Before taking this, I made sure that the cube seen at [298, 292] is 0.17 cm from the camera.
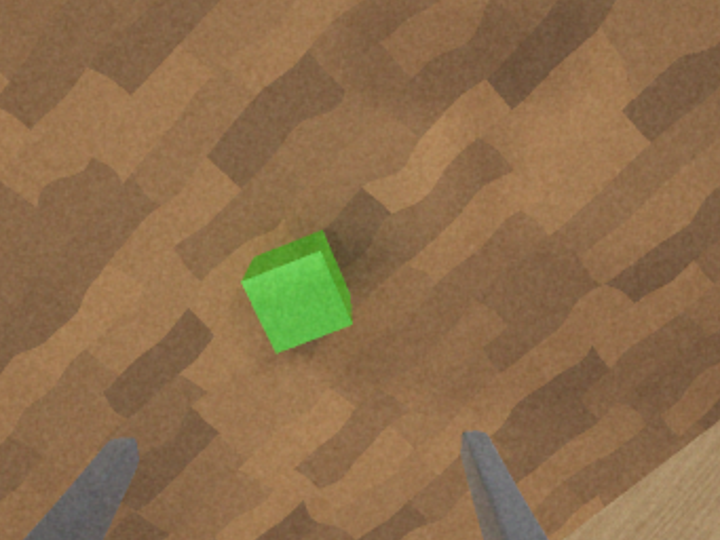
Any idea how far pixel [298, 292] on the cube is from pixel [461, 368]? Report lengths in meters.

0.079 m

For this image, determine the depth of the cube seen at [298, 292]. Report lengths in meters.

0.17 cm can't be right. It looks like about 0.165 m.

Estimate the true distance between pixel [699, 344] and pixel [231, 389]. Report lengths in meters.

0.186 m

